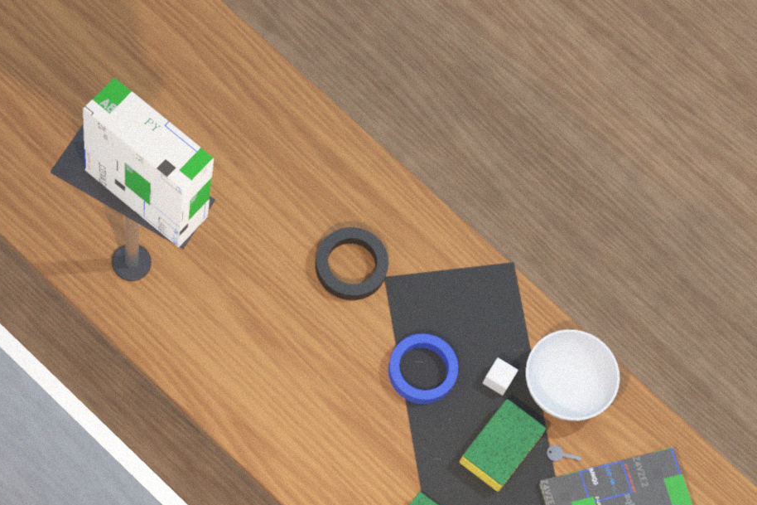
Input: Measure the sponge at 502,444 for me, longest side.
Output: 0.12 metres
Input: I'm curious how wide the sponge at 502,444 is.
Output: 0.07 metres
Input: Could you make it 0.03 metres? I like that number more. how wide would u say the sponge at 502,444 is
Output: 0.07 metres
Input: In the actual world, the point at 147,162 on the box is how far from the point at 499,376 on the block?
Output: 0.73 metres
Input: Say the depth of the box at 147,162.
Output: 2.73 metres
